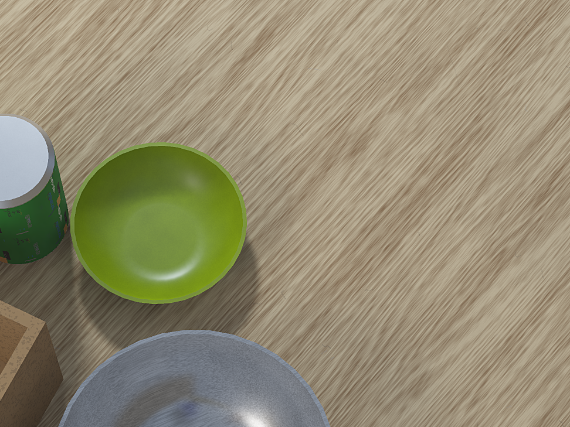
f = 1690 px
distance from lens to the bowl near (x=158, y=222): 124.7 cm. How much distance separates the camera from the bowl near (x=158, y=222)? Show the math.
Distance from the camera = 124.7 cm (from the question)
No estimate is needed, so the answer is 124.7 cm.
